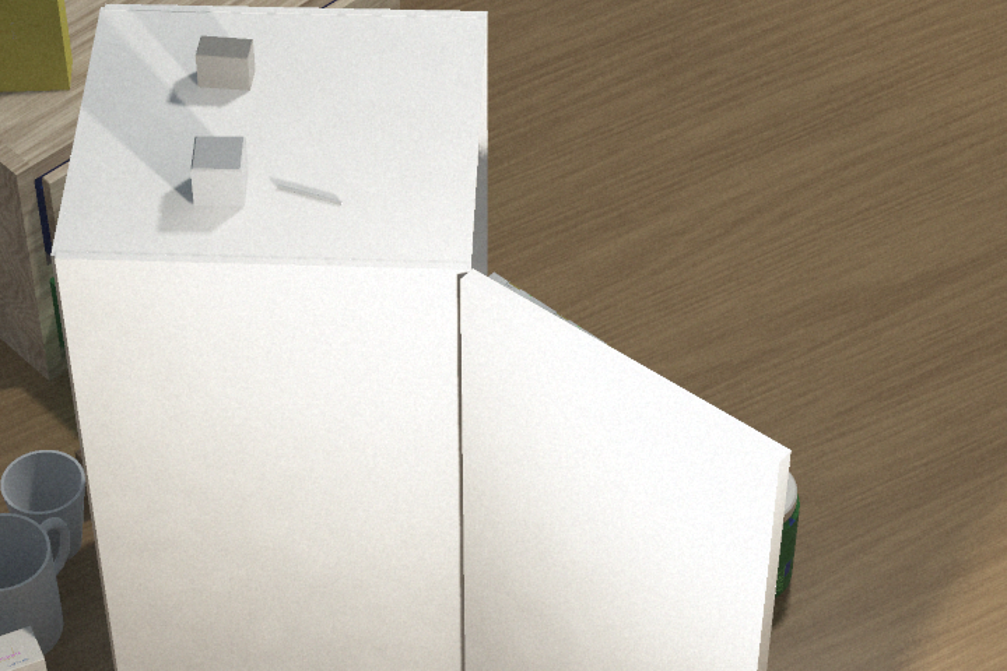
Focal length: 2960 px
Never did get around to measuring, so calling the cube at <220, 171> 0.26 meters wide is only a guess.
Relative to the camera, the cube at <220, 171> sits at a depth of 2.18 meters.
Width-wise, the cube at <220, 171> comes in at 0.04 meters.
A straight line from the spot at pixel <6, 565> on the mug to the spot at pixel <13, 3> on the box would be 0.52 meters long.
